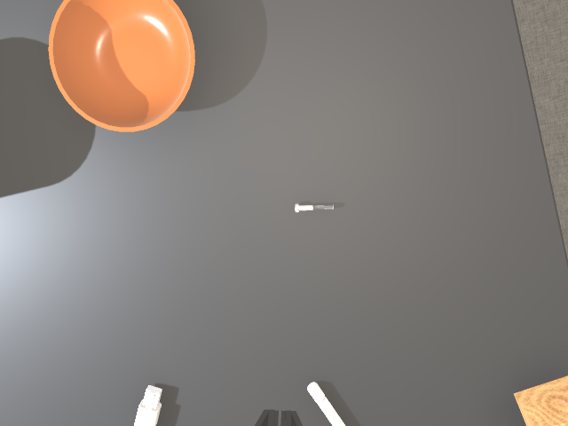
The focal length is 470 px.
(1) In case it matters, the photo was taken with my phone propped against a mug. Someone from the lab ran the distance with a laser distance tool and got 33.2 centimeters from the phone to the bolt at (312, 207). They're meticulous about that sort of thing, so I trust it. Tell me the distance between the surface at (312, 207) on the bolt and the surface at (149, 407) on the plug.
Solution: It comes to 20.5 centimeters.
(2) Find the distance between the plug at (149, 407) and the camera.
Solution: Depth: 37.1 centimeters.
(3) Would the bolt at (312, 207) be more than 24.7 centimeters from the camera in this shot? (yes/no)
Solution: yes
